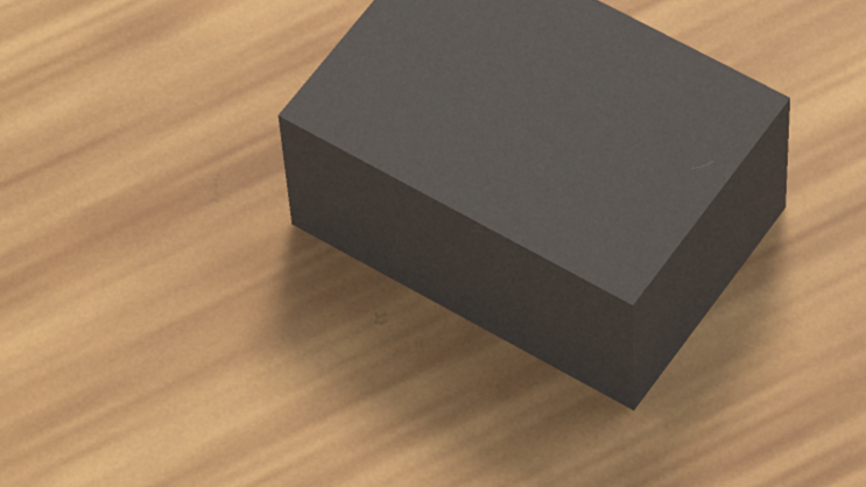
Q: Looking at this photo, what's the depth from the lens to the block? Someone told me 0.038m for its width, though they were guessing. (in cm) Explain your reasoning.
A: True size ≈ 7.2 cm
Opposite edges: (333, 48), (739, 269)
Apparent size = √((739 - 333)² + (269 - 48)²) = 462 px
Focal length ≈ 4360 px
Depth = focal length × true size / apparent size = 4360 × 7.2 / 462 = 67.9 cm
